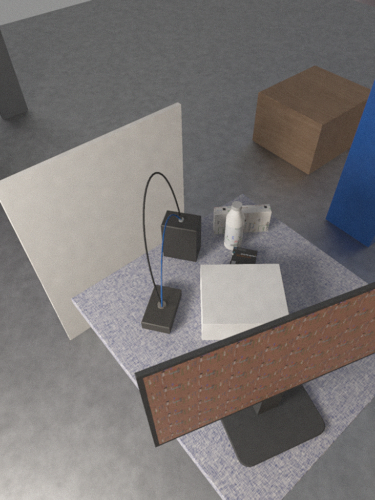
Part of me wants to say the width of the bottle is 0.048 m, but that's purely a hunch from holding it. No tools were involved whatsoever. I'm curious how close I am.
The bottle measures 0.053 m across.
